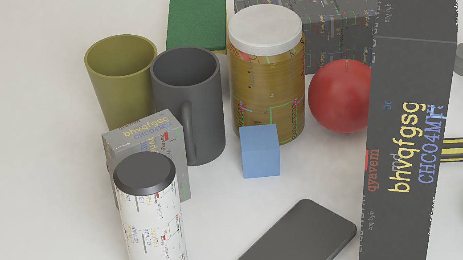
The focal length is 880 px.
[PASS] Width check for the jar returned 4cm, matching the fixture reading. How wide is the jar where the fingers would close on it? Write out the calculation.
Real size ≈ 4.0 cm, as given
So the width is 4.0 cm.
